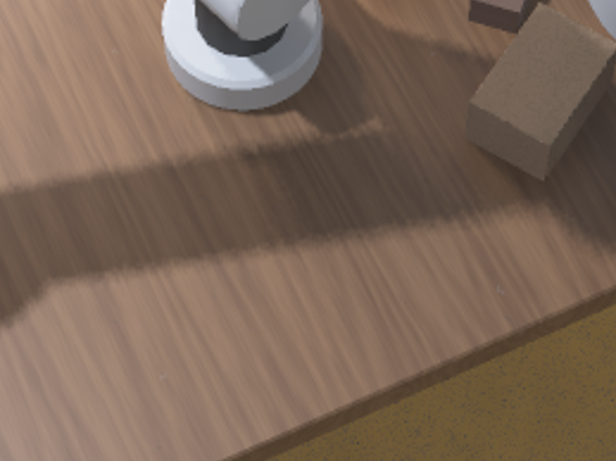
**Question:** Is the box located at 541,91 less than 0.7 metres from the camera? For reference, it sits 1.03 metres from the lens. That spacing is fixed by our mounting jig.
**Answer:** no

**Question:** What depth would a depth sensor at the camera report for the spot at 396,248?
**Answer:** around 1.03 metres

